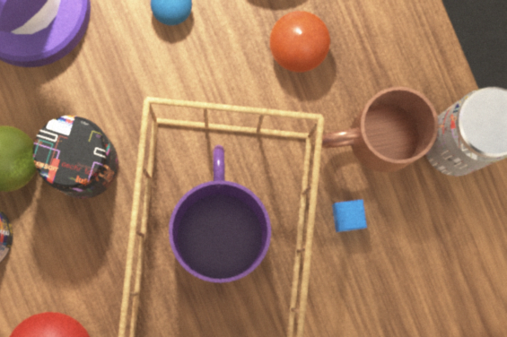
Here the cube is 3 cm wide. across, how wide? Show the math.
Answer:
Real size ≈ 3.0 cm, as given
So the width is 3.0 cm.
